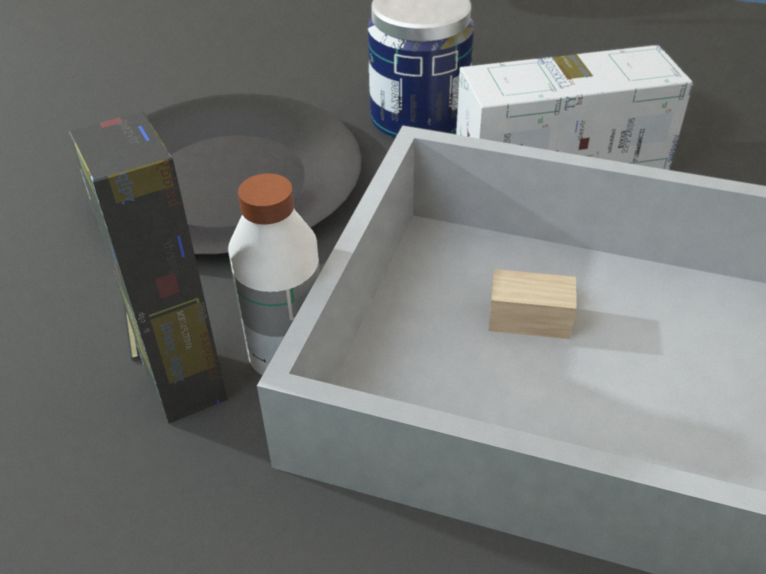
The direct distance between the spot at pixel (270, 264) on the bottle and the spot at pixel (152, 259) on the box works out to 2.7 inches.
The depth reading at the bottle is 18.6 inches.
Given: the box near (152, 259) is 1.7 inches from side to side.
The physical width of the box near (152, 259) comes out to 1.7 inches.
